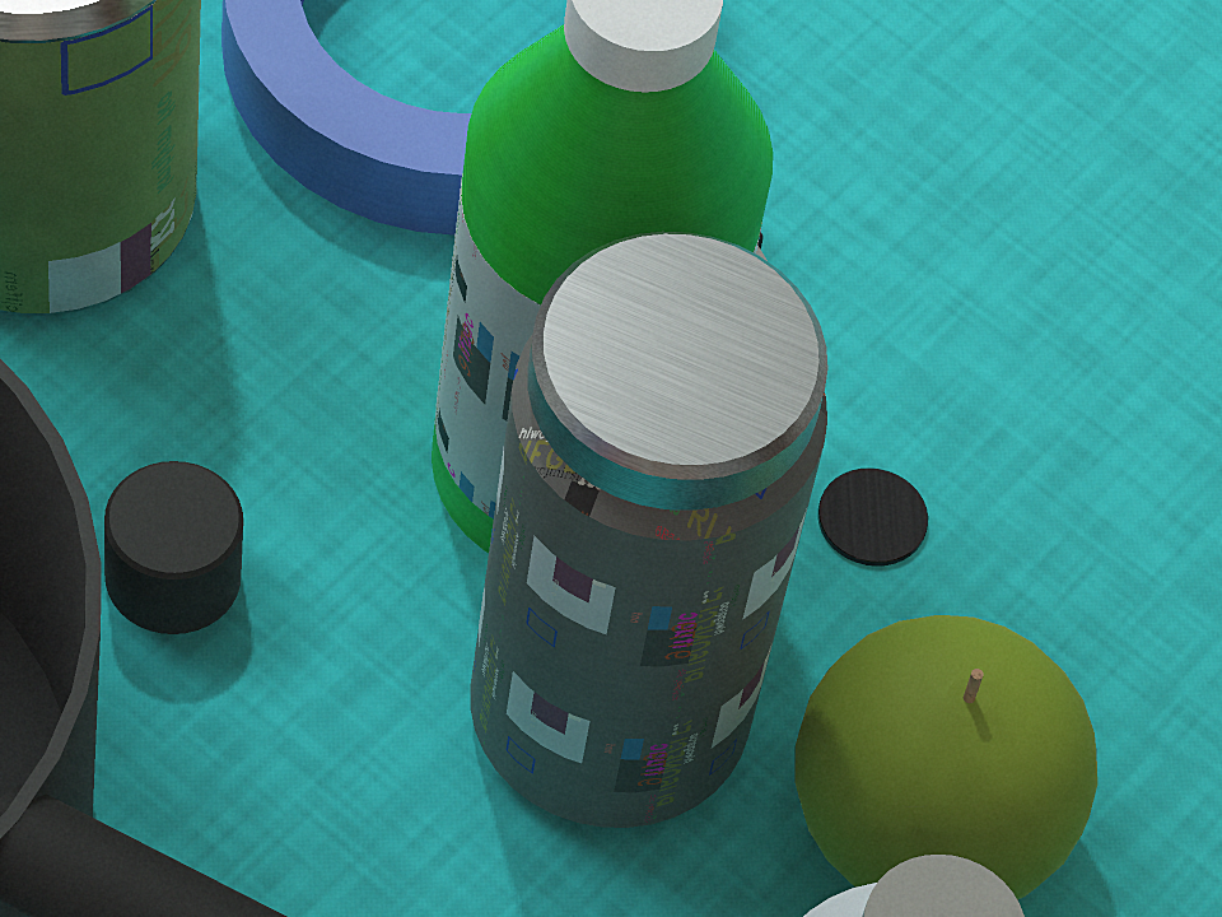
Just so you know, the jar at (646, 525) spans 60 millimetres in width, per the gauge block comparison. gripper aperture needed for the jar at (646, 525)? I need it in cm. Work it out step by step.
Physical span ≈ 6.0 cm (your figure)
Answer: 6.0 cm
